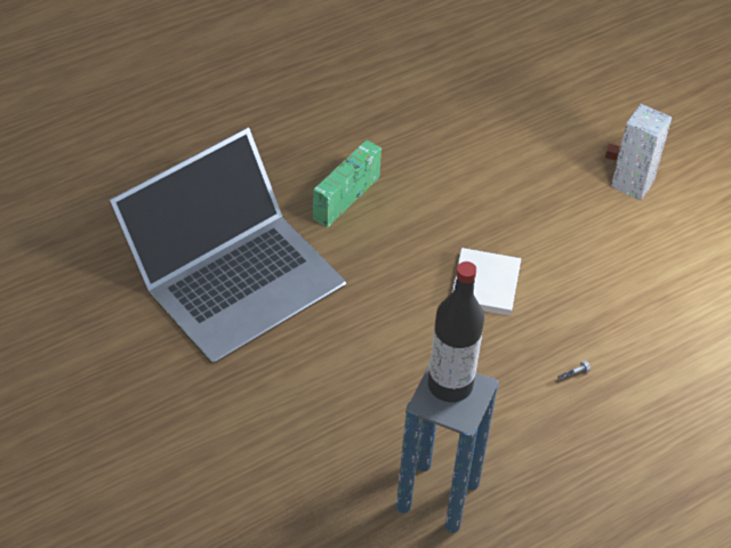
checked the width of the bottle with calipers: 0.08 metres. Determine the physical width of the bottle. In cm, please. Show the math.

Actual size: about 8.0 cm (as stated)
So the width is 8.0 cm.
